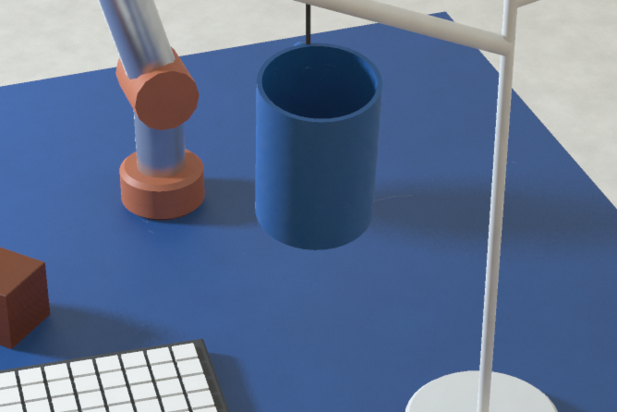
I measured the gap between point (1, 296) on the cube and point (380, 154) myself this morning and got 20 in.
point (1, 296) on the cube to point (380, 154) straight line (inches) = 20
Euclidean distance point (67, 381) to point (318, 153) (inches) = 17.1
